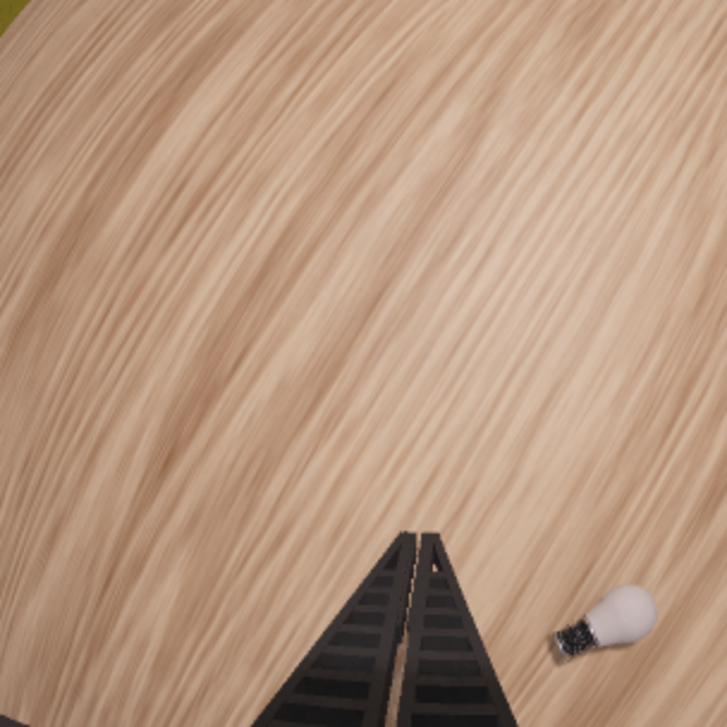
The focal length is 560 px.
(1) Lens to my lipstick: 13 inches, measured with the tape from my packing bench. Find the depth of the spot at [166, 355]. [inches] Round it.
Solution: Approximately 9 inches.
